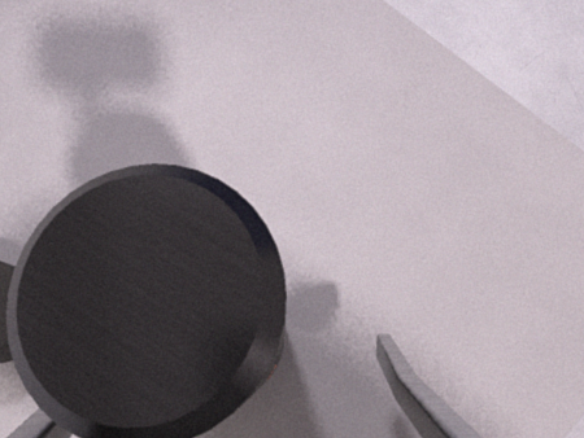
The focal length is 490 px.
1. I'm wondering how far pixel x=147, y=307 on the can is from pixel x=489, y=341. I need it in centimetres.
17.4 cm.
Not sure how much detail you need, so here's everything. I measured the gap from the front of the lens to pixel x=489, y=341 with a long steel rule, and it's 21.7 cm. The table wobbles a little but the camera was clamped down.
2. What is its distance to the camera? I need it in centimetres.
21.7 cm.
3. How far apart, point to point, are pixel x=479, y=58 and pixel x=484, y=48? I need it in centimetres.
0.7 cm.
